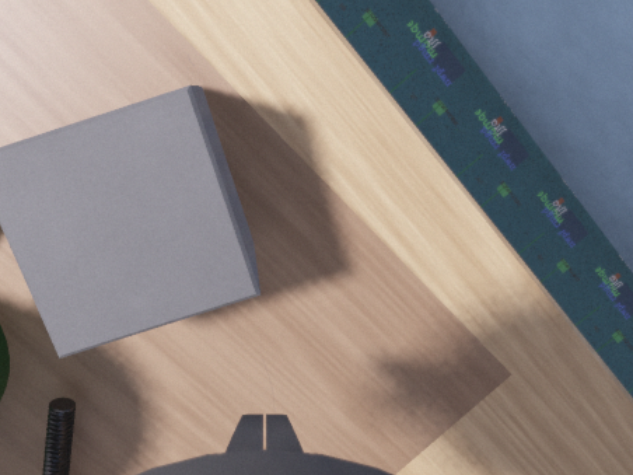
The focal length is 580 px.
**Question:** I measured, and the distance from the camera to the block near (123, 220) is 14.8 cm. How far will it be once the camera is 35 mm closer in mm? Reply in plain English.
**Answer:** It works out to 113 mm.

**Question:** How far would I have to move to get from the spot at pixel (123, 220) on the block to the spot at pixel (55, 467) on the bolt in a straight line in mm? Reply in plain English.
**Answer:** I get 120 mm.

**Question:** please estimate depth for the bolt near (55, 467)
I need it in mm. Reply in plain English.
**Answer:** It's 211 mm away.

